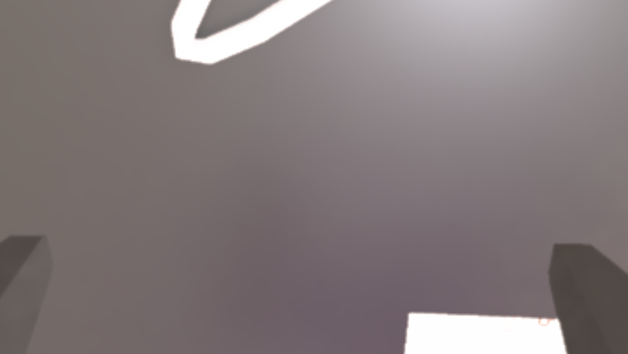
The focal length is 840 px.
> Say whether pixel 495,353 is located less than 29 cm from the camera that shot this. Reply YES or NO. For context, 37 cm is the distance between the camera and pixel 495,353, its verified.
NO
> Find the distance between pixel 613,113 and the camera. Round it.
about 31 cm
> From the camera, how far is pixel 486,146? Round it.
about 32 cm
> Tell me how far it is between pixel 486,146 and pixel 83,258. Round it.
about 17 cm
